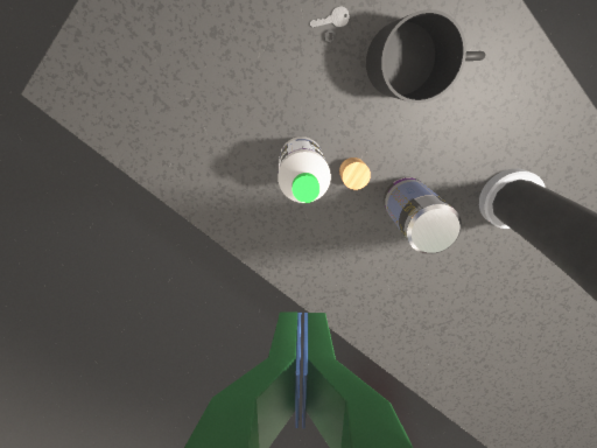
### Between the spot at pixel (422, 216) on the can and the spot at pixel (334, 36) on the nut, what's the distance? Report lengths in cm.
About 24.7 cm apart.

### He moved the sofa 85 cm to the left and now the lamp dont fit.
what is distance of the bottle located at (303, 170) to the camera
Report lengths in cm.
Maybe 38.9 cm.

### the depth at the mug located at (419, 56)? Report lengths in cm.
About 45.5 cm.

